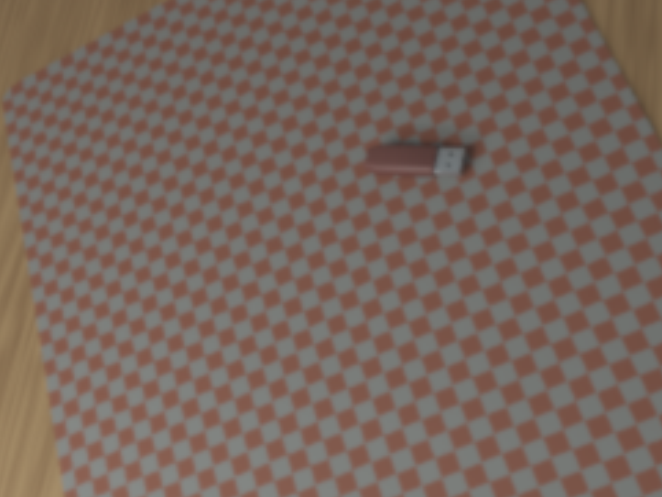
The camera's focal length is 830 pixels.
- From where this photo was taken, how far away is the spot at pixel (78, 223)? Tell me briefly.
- About 445 mm.
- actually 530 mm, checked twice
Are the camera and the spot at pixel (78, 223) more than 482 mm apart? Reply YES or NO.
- YES.
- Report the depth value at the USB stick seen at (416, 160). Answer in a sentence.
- The camera is 445 mm from the USB stick seen at (416, 160).
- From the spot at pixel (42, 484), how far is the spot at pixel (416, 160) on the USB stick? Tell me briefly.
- 274 mm
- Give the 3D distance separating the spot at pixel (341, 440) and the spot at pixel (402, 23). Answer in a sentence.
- It comes to 247 mm.
